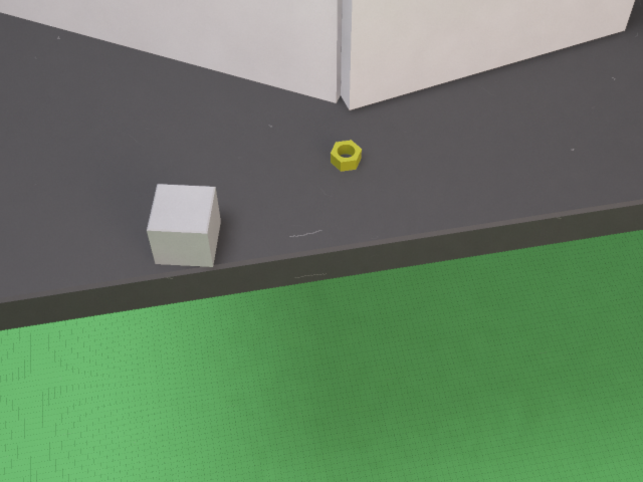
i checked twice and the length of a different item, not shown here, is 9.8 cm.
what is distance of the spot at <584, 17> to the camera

about 58.2 cm

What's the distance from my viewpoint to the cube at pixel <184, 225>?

about 47.5 cm

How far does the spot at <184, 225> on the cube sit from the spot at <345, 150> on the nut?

about 11.9 cm

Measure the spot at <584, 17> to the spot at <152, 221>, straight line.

about 30.5 cm

